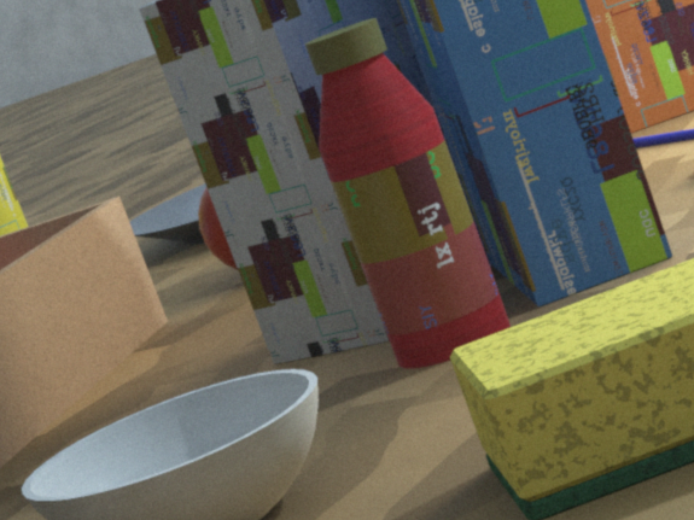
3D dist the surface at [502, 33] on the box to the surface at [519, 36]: 7 millimetres.
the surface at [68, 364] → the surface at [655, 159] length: 326 millimetres.
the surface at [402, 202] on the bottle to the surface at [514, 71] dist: 77 millimetres.
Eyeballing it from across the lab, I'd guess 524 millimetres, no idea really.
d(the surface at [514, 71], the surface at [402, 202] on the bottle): 77 millimetres.
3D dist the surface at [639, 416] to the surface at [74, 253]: 522 millimetres.
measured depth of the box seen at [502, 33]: 834 millimetres.
